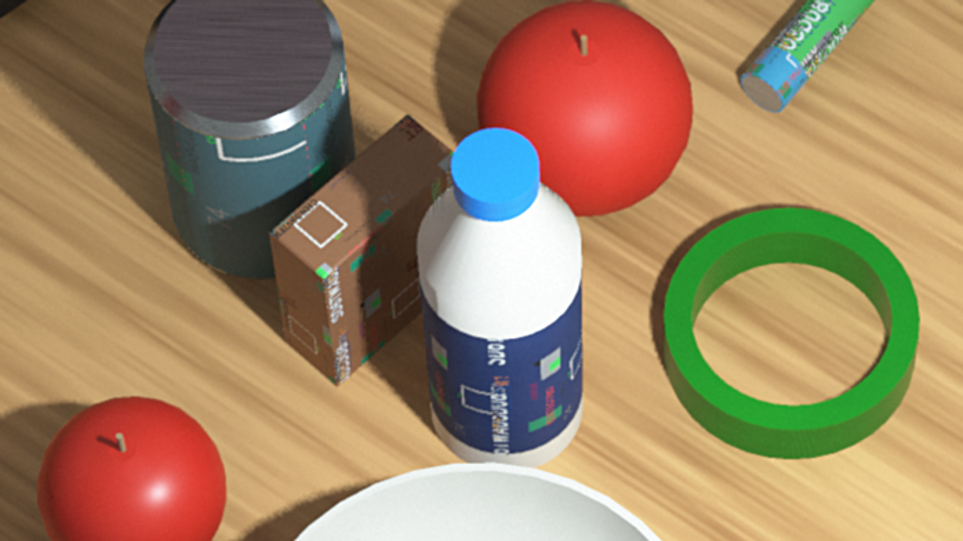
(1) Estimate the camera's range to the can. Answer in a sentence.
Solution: The can has a depth from the camera of 1.4 m.
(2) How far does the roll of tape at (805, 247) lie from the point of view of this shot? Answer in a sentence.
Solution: The camera sees the roll of tape at (805, 247) at a depth of 1.49 m.
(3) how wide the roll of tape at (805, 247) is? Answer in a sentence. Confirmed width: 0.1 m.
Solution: For the roll of tape at (805, 247), the width is 0.1 m.
